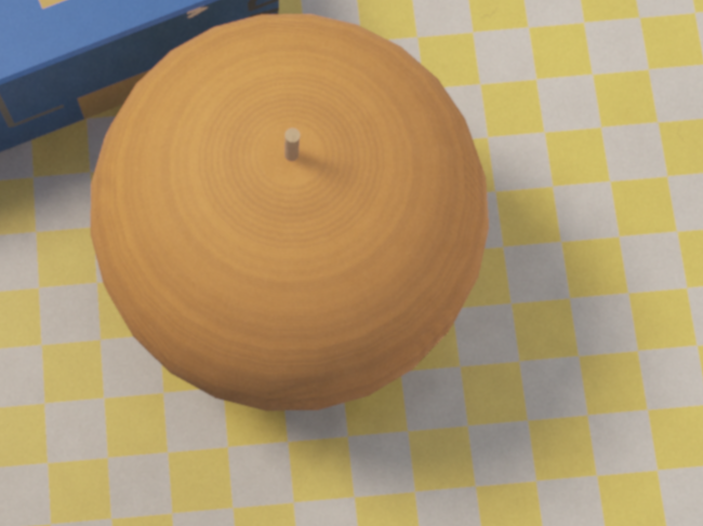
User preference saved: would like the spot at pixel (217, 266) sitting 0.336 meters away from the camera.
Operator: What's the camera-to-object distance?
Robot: 0.245 meters
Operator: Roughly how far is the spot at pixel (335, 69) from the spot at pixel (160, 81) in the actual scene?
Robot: 0.033 meters
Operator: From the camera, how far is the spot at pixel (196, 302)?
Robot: 0.249 meters
